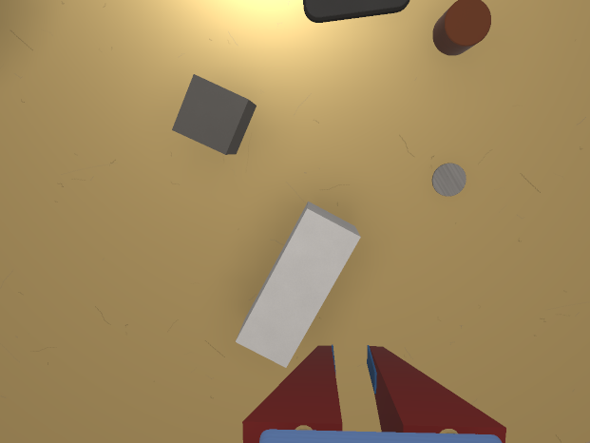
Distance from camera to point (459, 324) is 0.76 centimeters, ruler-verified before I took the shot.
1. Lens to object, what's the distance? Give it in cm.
0.76 centimeters can't be right. It looks like about 32 centimeters.
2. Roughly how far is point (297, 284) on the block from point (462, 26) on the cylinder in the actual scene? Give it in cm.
19 centimeters.
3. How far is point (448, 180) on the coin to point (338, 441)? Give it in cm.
24.4 centimeters.
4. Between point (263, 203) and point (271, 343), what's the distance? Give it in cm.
9.9 centimeters.
